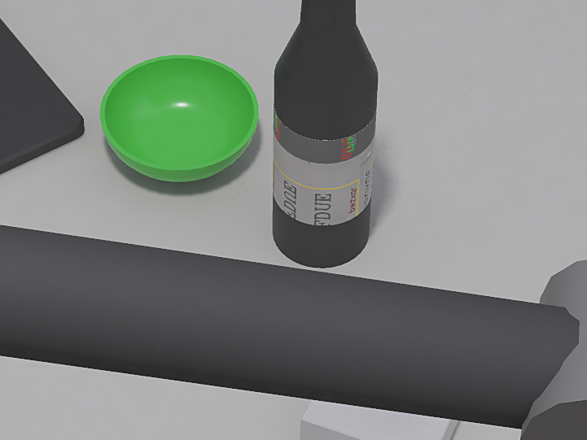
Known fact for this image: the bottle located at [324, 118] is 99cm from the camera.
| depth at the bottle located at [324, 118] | 99cm |
